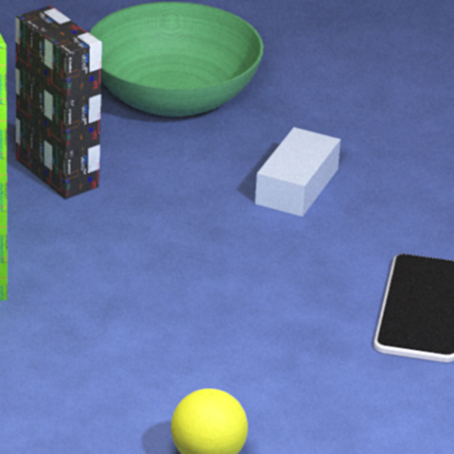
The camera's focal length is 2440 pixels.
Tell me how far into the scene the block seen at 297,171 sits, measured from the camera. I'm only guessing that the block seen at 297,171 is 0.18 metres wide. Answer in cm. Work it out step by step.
Actual size: about 6.1 cm
Opposite edges: (273, 153), (321, 189)
Size in pixels = sqrt((321 - 273)^2 + (189 - 153)^2) = 60 px
Depth = focal length * actual size / size in pixels = 2440 * 6.1 / 60 = 248.1 cm
